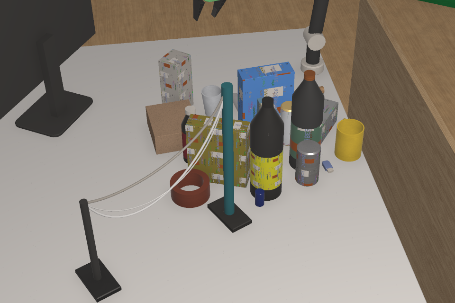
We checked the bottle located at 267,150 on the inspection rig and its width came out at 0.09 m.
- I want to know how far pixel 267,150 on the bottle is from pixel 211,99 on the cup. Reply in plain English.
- The straight-line distance between pixel 267,150 on the bottle and pixel 211,99 on the cup is 0.44 m.
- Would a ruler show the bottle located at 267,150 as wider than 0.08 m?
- yes
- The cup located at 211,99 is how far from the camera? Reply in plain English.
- The cup located at 211,99 is at a depth of 2.44 m.
